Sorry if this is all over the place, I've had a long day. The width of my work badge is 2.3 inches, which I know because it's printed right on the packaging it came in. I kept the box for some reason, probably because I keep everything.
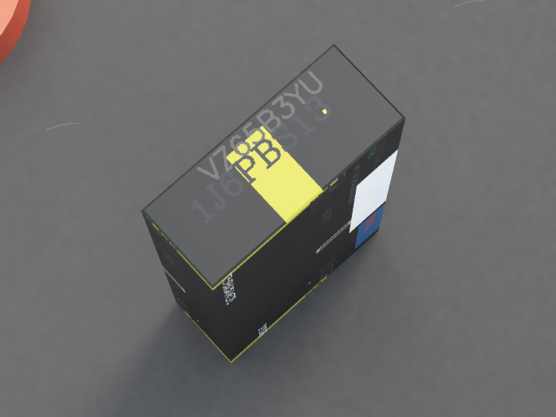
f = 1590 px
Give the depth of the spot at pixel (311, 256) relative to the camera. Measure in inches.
~25 inches
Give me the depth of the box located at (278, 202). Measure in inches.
~21.3 inches
